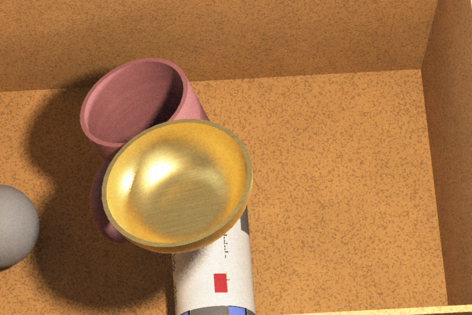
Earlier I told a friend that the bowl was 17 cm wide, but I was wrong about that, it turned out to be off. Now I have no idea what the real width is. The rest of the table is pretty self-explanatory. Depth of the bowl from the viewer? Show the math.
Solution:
True size ≈ 9.4 cm
Opposite edges: (102, 186), (251, 186)
Size in the image = 251 - 102 = 149 px
Focal length ≈ 2010 px
Distance from the camera = focal length × true size / size in the image = 2010 × 9.4 / 149 = 126.8 cm
